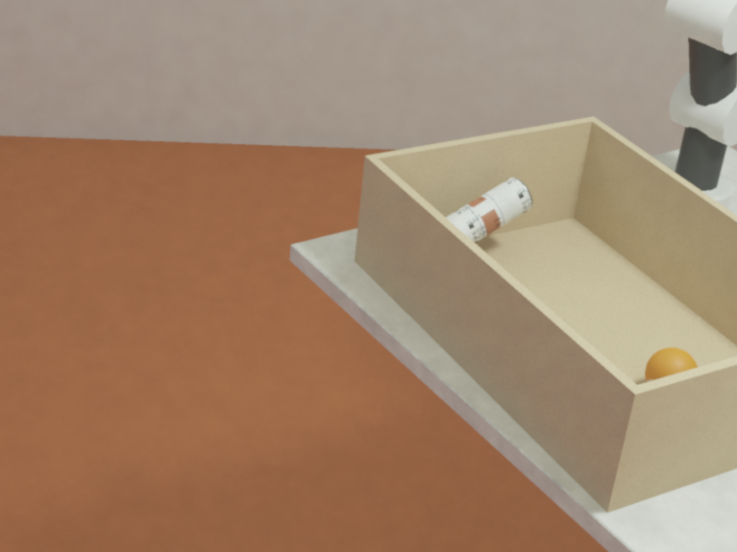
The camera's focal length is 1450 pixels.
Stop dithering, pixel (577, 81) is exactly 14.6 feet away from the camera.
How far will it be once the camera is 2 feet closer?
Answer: That would be 12.6 feet.
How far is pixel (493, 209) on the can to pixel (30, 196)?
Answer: The straight-line distance between pixel (493, 209) on the can and pixel (30, 196) is 7.5 feet.
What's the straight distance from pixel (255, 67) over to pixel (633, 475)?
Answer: Taking depth into account, pixel (255, 67) and pixel (633, 475) are 9.4 feet apart.
